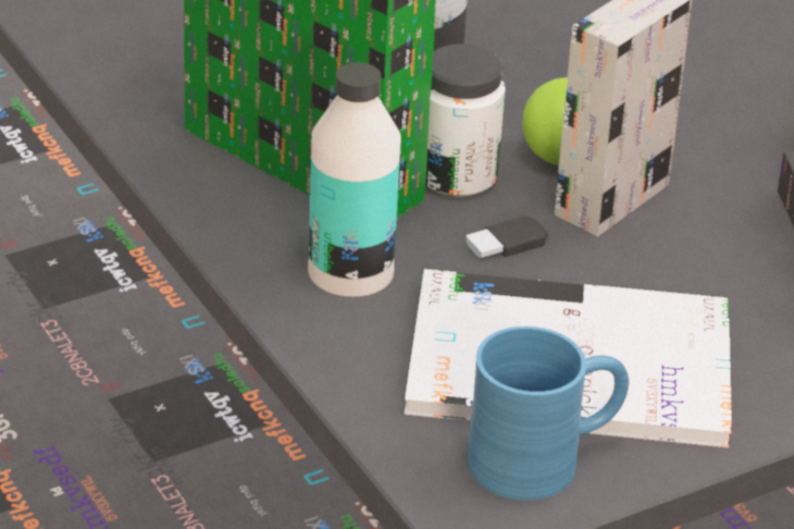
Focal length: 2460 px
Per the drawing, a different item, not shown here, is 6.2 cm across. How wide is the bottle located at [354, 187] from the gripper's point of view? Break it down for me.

Depth ≈ 167.8 cm
Edge pixels: (311, 178), (397, 180)
Size in the image = √((397 − 311)² + (180 − 178)²) = 86 px
Physical size = depth × size in the image / focal length = 167.8 × 86 / 2460 = 5.9 cm
